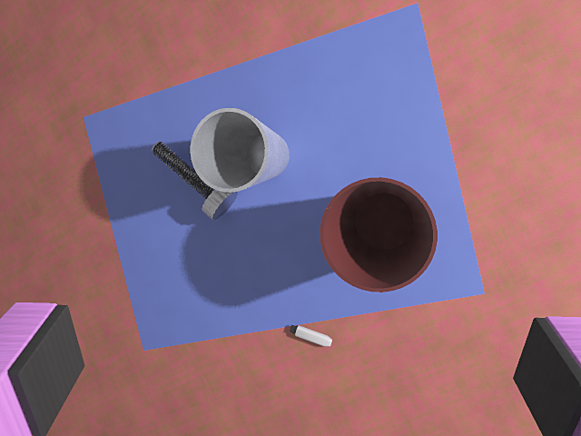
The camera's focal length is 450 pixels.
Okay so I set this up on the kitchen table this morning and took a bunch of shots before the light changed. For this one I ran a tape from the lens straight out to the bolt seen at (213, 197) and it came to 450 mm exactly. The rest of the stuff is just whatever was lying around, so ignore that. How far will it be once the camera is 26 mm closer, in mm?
Going by the figure you gave, it's 424 mm.
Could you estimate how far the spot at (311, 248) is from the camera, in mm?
Depth: 468 mm.
